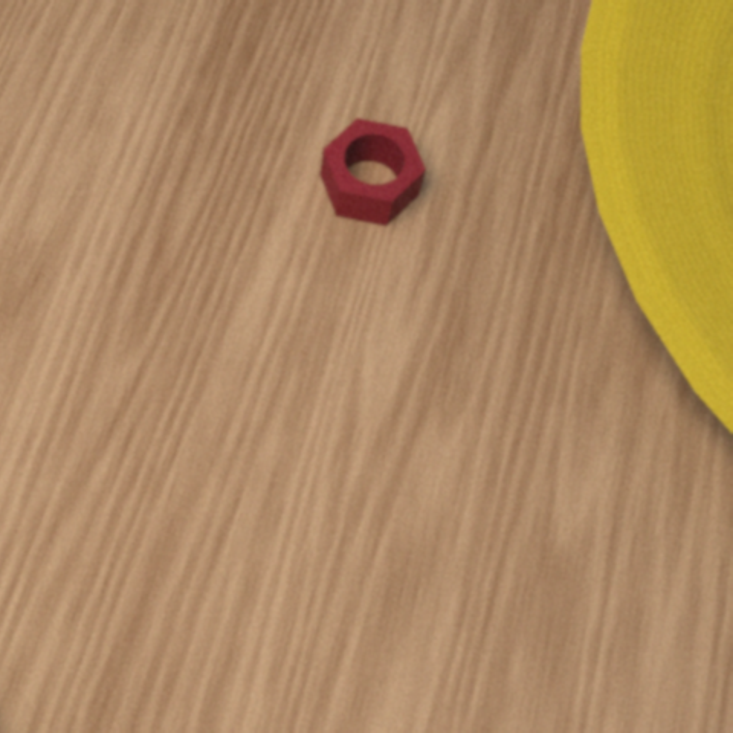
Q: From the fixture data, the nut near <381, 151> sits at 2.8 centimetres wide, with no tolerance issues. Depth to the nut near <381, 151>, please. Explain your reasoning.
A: True size = 2.8 cm (as stated)
Endpoints: (322, 162), (422, 182)
Size in the image = √((422 − 322)² + (182 − 162)²) = 102 px
Focal length ≈ 1220 px
Distance = focal length × true size / size in the image = 1220 × 2.8 / 102 = 33.5 cm
